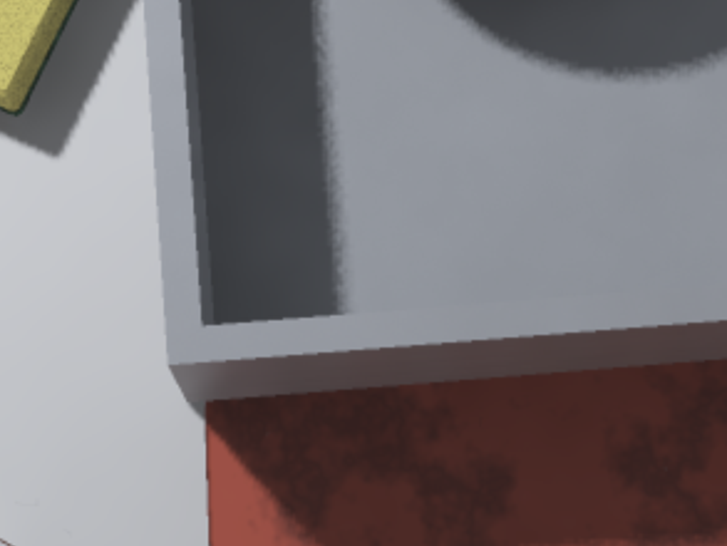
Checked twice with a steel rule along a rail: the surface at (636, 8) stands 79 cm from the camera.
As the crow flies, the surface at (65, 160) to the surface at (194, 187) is 8 cm.
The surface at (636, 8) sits 79 cm from the camera.
